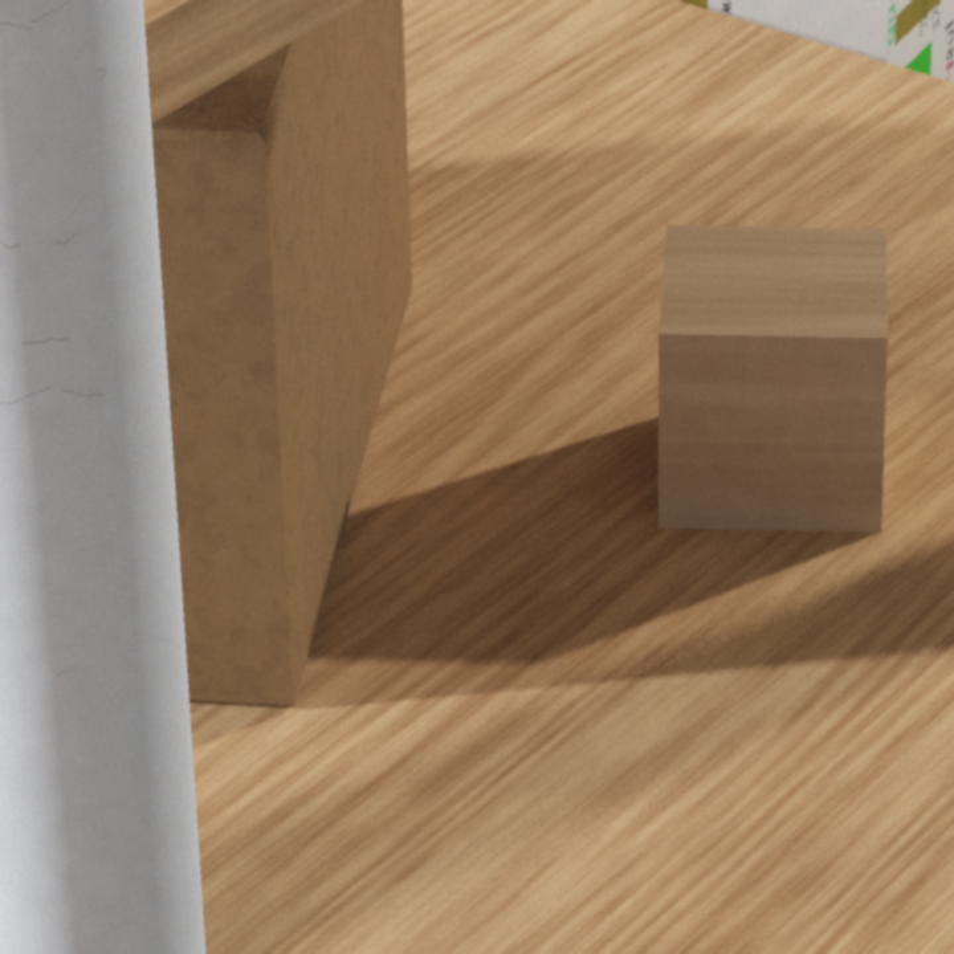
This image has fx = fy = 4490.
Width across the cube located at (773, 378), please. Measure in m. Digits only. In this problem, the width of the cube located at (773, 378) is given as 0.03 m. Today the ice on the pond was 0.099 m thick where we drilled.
0.03
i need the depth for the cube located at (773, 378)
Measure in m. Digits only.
0.595
